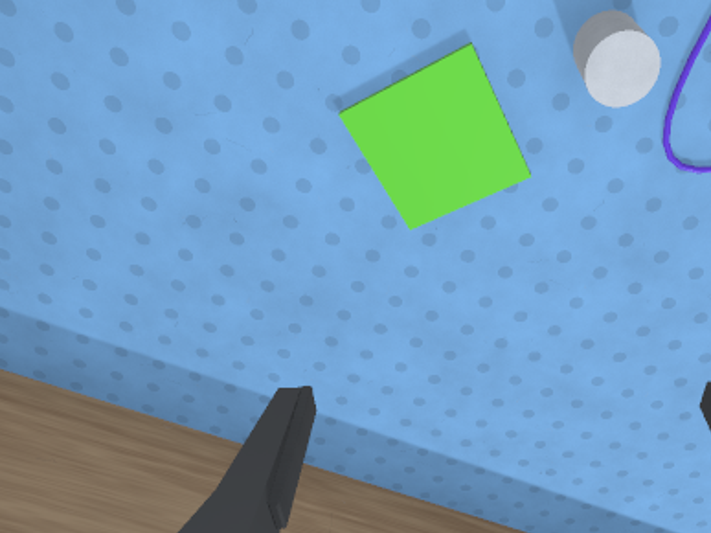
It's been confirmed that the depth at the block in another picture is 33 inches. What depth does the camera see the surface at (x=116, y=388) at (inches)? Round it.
About 24 inches.

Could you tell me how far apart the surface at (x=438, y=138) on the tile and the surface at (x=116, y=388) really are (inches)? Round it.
About 16 inches.

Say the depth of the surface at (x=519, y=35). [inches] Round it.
About 14 inches.

